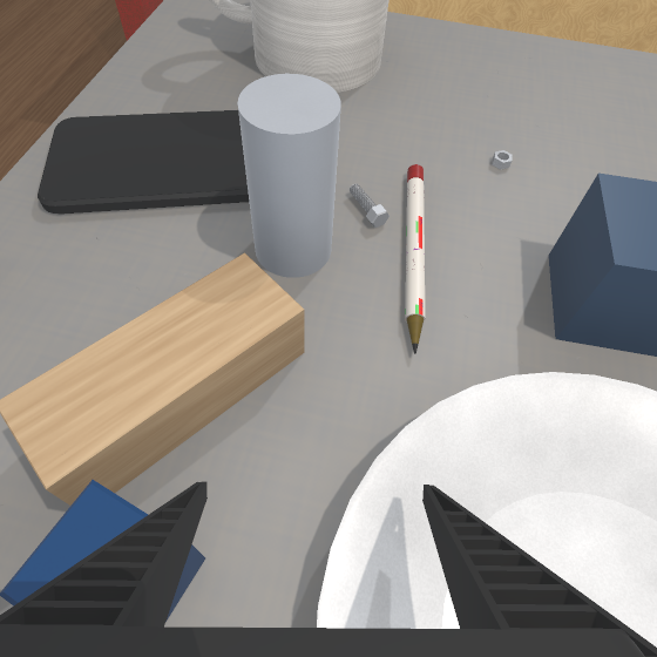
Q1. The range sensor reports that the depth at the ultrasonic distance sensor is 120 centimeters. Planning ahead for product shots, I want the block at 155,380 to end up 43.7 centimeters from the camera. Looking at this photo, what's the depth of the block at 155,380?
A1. ~16.5 centimeters

